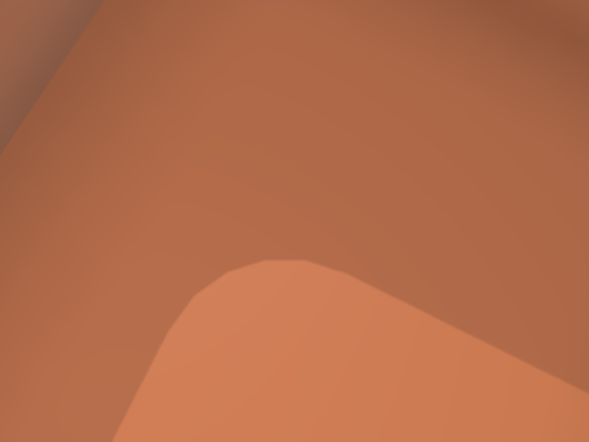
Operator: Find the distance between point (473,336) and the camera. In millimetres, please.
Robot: 184mm.
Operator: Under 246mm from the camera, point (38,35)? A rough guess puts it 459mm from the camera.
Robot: Yes.
